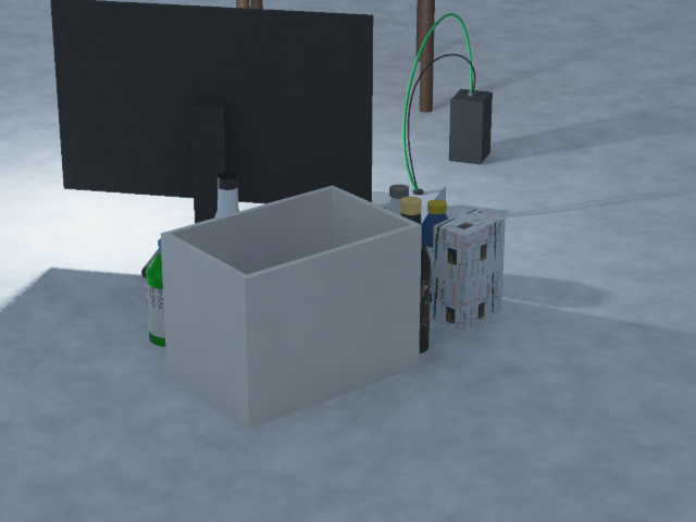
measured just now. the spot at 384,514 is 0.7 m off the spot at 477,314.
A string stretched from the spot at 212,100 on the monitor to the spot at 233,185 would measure 0.28 m.
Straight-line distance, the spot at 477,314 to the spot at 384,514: 0.7 m.
